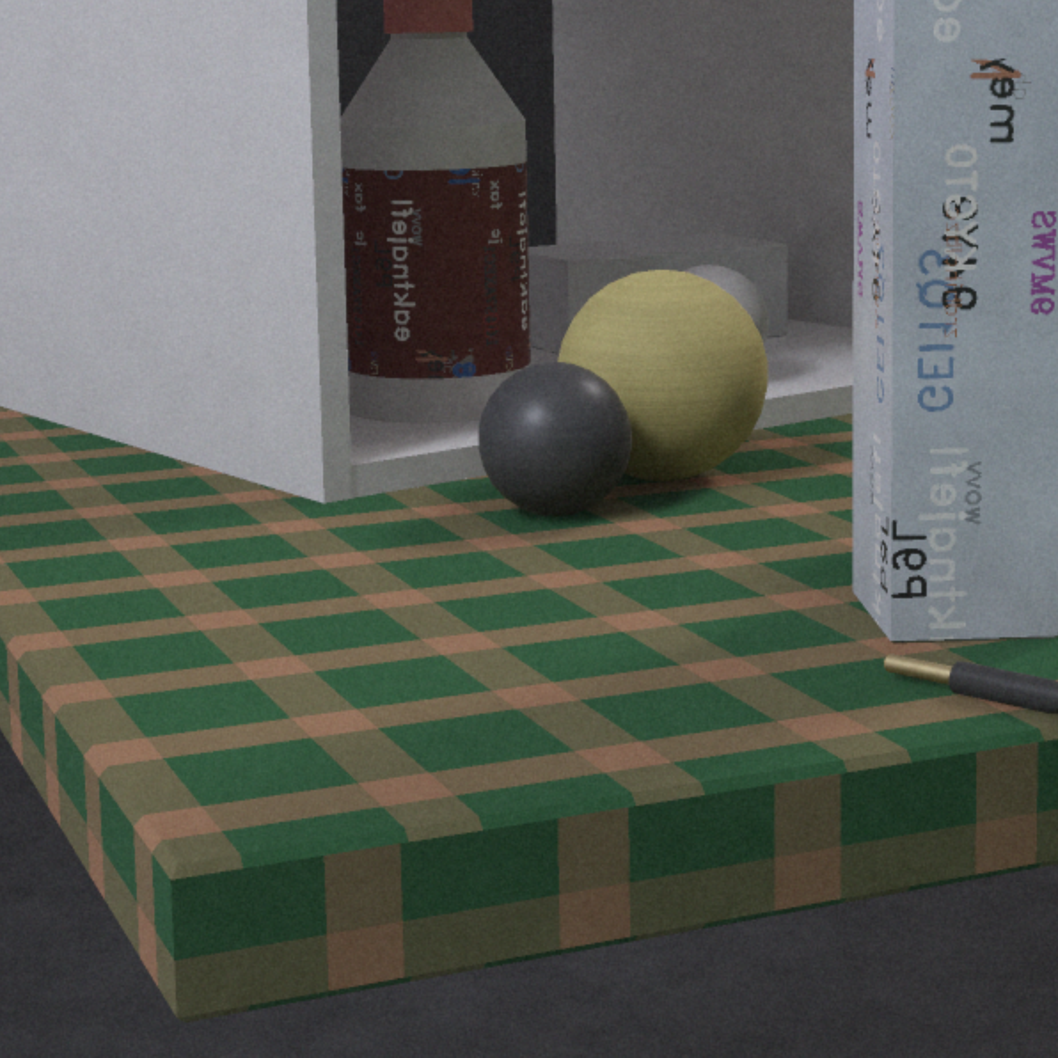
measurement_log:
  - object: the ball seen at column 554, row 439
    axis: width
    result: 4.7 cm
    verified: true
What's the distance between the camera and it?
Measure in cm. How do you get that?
True span = 4.7 cm (given)
Edge pixels: (478, 439), (631, 439)
Span in pixels = 631 - 478 = 153 px
Focal length ≈ 2340 px
Depth = focal length * true span / span in pixels = 2340 * 4.7 / 153 = 71.9 cm
